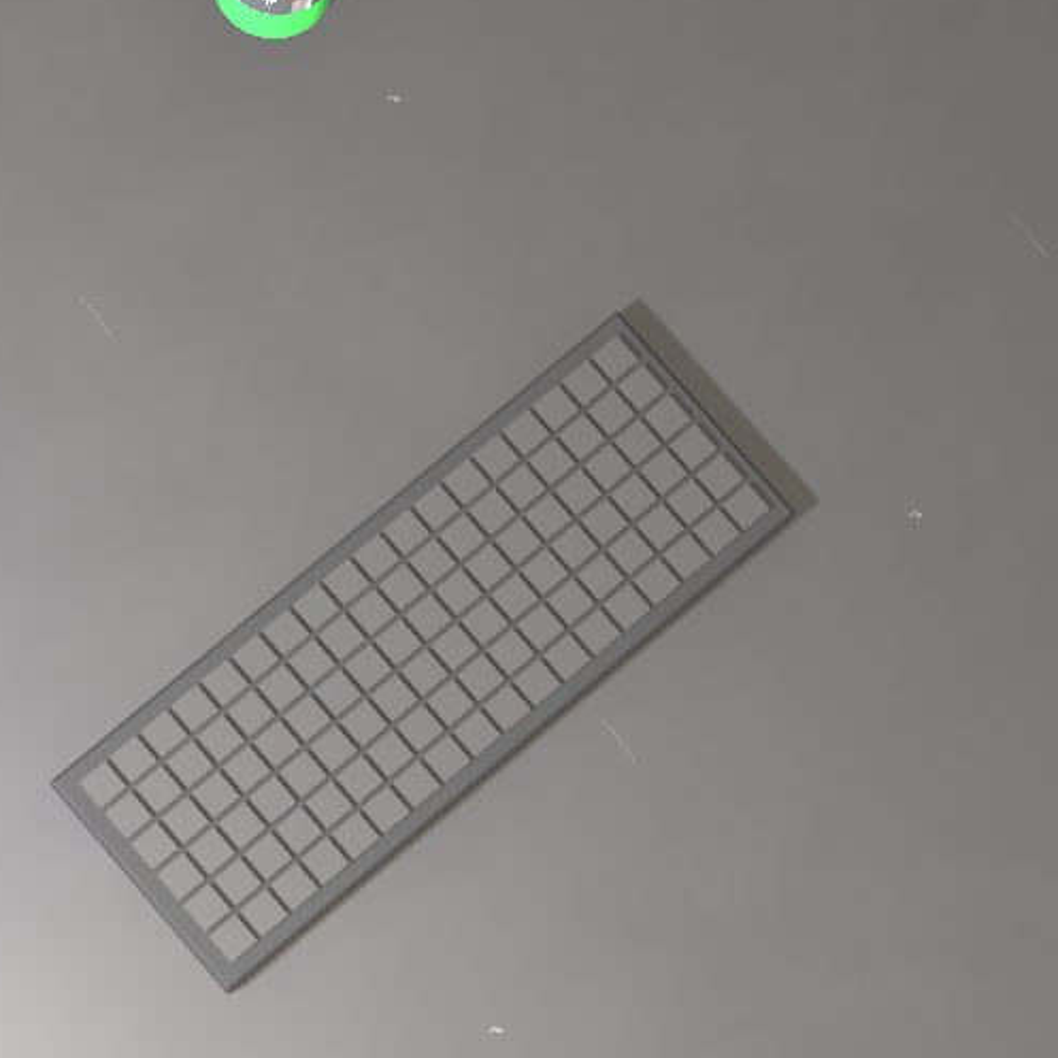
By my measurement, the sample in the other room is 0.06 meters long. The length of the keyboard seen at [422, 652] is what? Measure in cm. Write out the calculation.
Distance: about 274.8 cm
Edges: (139, 887), (704, 411)
Span in pixels = sqrt((704 - 139)^2 + (887 - 411)^2) = 739 px
Focal length: about 5770 px
Physical span = distance * span in pixels / focal length = 274.8 * 739 / 5770 = 35.2 cm
